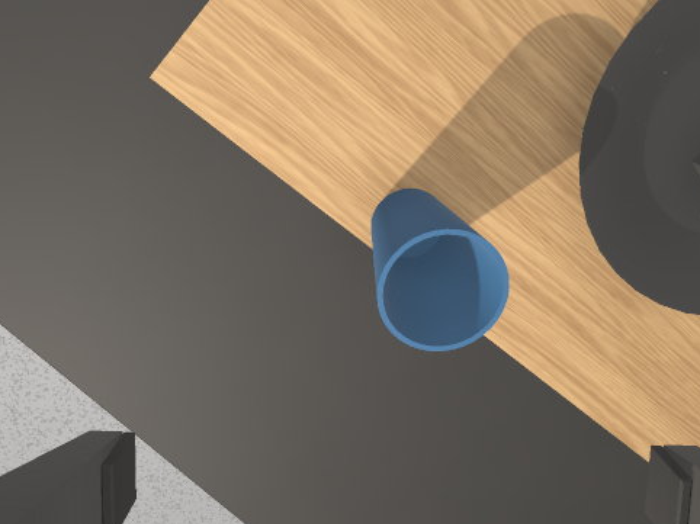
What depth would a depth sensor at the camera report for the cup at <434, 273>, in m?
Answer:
0.449
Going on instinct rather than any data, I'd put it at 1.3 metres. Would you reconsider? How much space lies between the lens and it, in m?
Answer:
0.449
